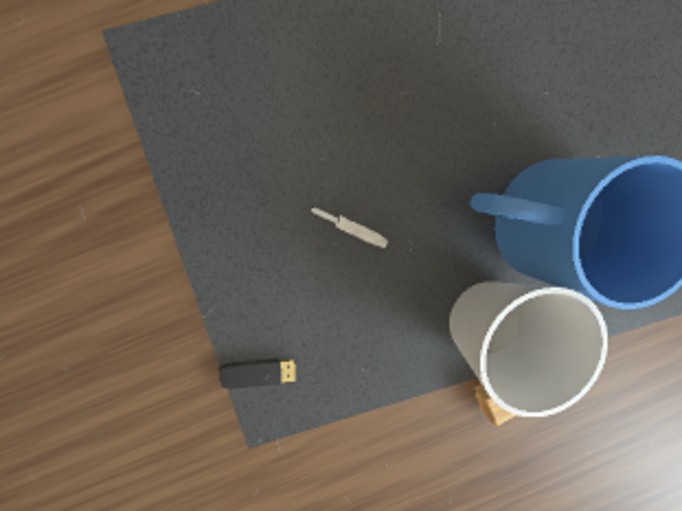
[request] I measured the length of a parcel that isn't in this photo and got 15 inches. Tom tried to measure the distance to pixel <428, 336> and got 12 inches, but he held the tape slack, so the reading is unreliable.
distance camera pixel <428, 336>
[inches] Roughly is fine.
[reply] 15 inches.
